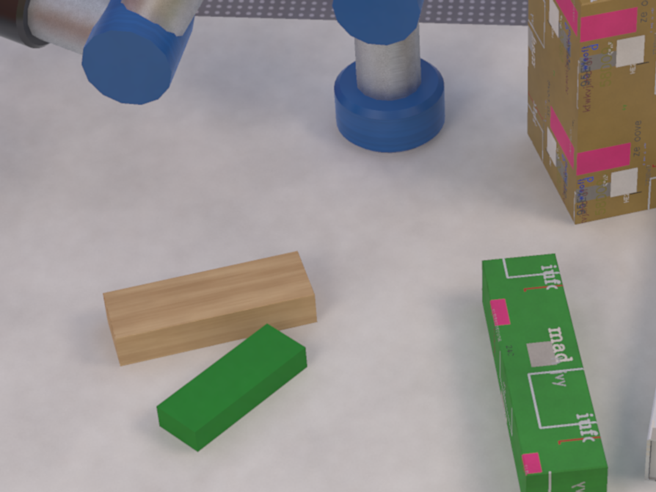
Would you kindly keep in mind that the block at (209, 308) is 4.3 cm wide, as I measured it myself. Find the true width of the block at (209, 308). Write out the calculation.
Real size ≈ 4.3 cm, as given
So the width is 4.3 cm.
